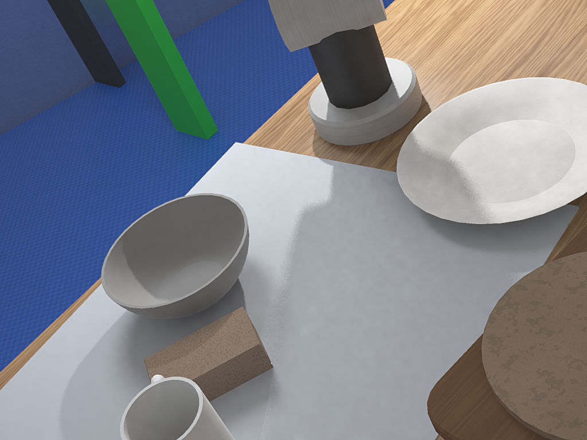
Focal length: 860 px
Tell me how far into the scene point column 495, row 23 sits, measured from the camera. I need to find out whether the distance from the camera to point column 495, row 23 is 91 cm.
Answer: 107.5 cm
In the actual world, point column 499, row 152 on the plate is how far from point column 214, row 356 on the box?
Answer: 35.8 cm
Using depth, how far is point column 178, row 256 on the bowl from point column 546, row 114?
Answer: 41.6 cm
